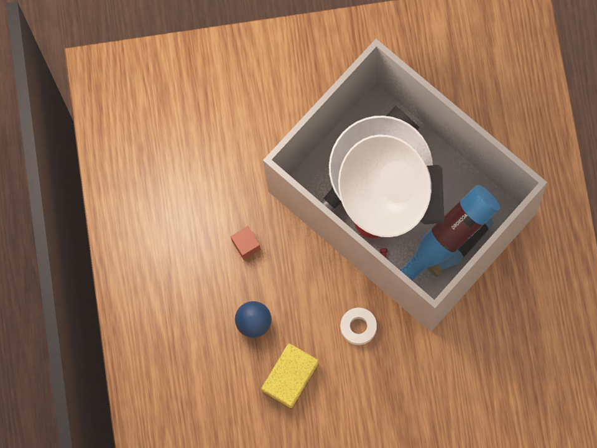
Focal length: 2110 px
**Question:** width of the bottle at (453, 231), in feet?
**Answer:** around 0.2 ft

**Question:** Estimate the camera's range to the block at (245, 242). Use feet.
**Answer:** around 12.6 ft

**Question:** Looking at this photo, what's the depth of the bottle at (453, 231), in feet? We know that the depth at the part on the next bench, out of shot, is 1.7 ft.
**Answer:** around 12.3 ft

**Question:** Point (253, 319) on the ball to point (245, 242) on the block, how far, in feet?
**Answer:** around 0.5 ft

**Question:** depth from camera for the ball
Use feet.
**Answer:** around 12.4 ft

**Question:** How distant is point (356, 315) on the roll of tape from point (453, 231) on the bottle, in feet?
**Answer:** around 0.8 ft

